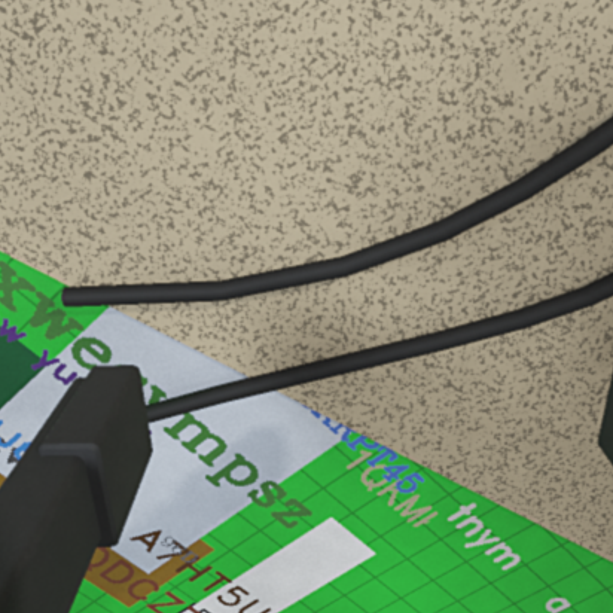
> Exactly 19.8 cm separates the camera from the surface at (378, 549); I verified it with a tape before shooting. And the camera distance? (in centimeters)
19.8
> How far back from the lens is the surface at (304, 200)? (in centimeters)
13.9
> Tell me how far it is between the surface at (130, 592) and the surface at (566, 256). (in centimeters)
19
